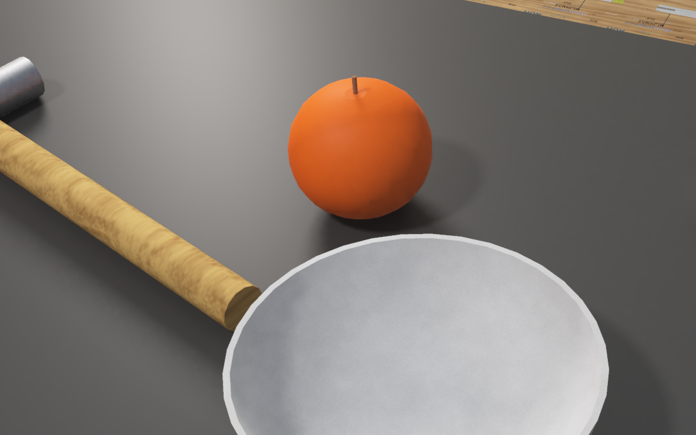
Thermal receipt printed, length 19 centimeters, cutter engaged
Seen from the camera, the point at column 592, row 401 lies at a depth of 50 centimeters.
